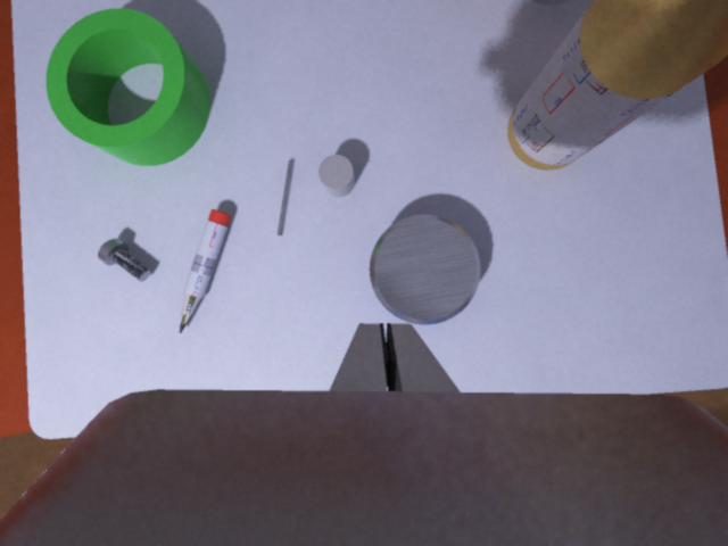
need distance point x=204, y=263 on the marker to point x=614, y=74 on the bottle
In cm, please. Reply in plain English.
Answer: Roughly 30.4 cm.
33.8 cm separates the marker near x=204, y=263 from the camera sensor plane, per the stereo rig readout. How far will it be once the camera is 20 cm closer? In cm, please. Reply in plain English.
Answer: Going by the figure you gave, it's 13.8 cm.
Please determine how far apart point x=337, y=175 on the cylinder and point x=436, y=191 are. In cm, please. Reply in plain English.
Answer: 8.6 cm
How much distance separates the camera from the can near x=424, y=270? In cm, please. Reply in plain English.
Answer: That's 31.2 cm.
